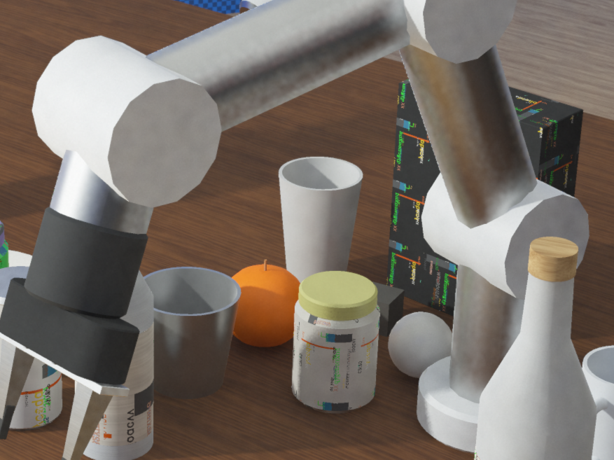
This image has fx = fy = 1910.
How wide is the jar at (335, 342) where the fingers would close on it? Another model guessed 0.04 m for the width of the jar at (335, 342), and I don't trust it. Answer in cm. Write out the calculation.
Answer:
Depth ≈ 157.9 cm
Edges: (293, 339), (377, 344)
Size in the image = √((377 − 293)² + (344 − 339)²) = 84 px
True size = depth × size in the image ÷ focal length = 157.9 × 84 ÷ 1910 = 6.9 cm
